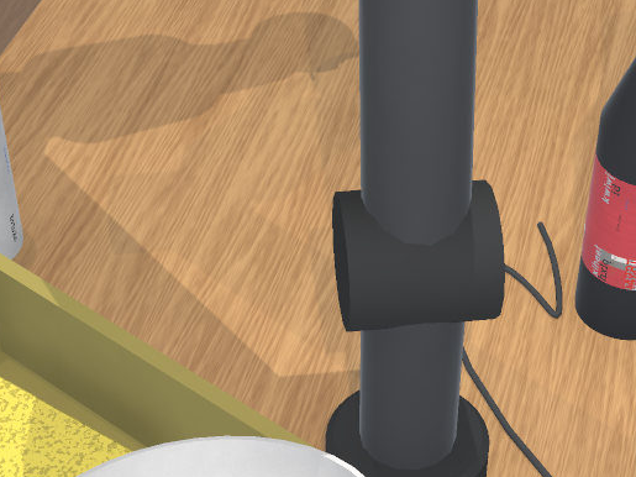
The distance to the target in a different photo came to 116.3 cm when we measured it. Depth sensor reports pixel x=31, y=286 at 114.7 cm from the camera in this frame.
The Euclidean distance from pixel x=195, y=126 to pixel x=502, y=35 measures 32.9 cm.
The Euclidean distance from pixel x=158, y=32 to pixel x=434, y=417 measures 66 cm.
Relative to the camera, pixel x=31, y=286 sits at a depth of 114.7 cm.
